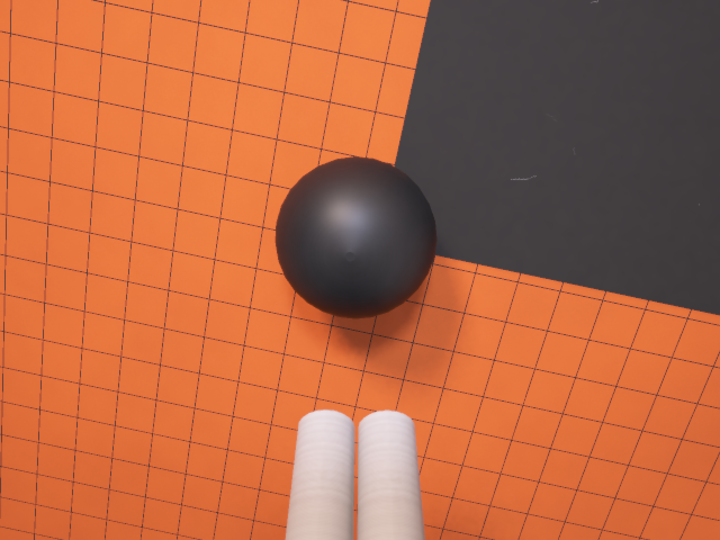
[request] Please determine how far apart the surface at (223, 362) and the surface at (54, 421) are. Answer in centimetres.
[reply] 8.9 cm
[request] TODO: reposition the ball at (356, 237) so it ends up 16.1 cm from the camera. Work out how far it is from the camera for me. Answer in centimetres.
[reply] 15.1 cm
